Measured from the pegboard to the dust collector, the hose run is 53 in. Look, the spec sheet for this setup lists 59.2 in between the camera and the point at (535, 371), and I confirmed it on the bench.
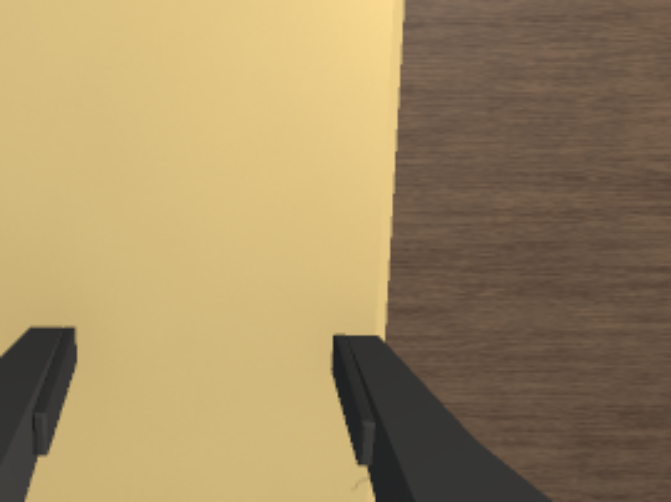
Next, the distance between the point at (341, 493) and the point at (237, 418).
around 1.2 in
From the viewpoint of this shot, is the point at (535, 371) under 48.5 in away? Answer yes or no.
no
